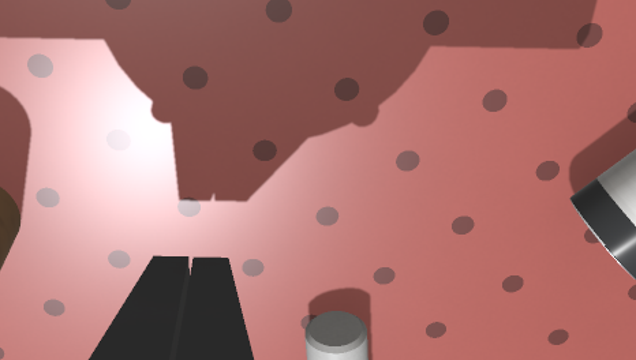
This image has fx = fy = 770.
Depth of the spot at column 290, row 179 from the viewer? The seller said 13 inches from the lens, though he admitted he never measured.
The depth is 6 inches.
